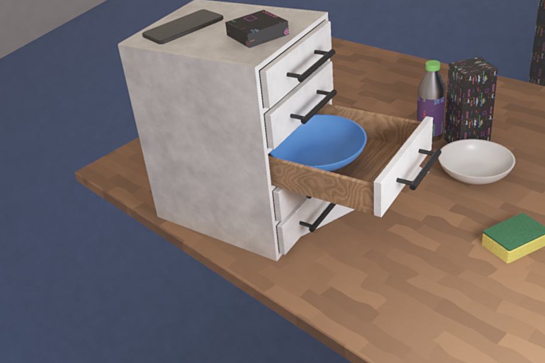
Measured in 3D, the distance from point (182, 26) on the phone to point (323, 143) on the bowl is 35 cm.
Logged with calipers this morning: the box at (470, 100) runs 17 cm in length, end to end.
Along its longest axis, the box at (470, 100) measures 17 cm.
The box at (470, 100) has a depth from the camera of 129 cm.
